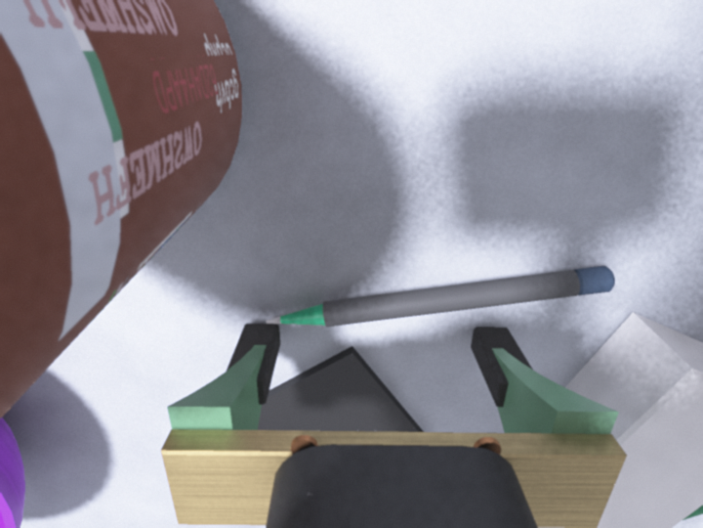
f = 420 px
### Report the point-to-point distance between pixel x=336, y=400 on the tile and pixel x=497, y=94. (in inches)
4.1 inches

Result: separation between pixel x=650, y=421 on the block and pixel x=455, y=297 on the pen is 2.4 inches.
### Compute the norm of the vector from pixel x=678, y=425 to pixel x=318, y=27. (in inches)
5.4 inches

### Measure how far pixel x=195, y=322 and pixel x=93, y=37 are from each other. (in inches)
4 inches

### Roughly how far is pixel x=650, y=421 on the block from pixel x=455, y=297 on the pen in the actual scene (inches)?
2.4 inches

